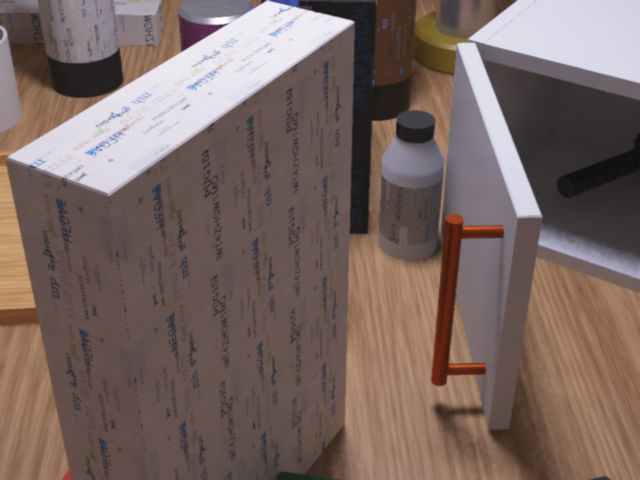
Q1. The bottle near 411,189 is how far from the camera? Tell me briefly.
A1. Close to 78.3 centimeters.

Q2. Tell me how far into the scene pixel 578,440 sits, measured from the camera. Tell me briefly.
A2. Somewhere near 66.1 centimeters.

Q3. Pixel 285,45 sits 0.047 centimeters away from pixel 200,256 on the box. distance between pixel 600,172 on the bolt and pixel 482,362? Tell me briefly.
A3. 25.7 centimeters or so.

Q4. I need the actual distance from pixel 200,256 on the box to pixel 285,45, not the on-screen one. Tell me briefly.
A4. That 0.047 centimeters doesn't fit this picture. I'd estimate 11.3 centimeters.

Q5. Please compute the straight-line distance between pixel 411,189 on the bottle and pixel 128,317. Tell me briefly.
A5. My estimate is 40.8 centimeters.

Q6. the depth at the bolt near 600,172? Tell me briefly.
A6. Approximately 85.3 centimeters.

